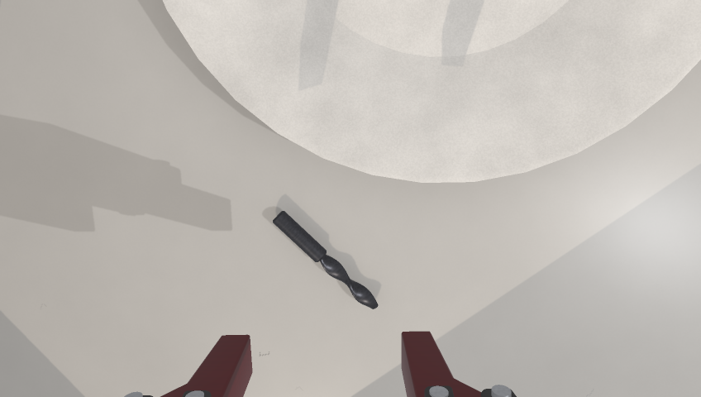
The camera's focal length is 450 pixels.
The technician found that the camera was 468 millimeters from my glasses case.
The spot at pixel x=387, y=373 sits 244 millimeters from the camera.
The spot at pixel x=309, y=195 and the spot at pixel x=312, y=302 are 57 millimeters apart.
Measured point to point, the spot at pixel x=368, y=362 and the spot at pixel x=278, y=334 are 51 millimeters apart.
